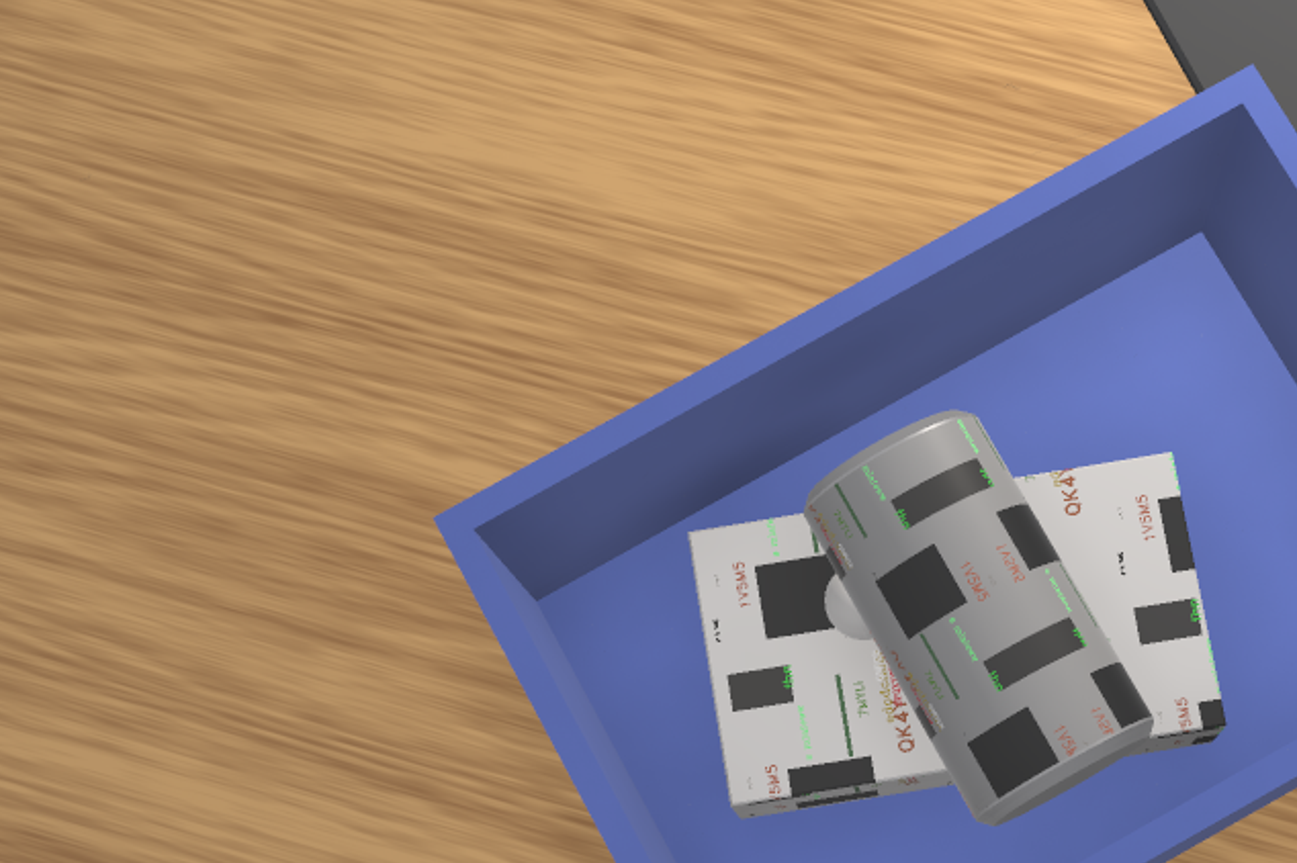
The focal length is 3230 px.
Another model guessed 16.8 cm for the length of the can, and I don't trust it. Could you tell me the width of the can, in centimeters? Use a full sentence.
The width of the can is 6.4 cm.

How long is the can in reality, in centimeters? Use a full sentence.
The overall length of the can works out to 12.3 cm.

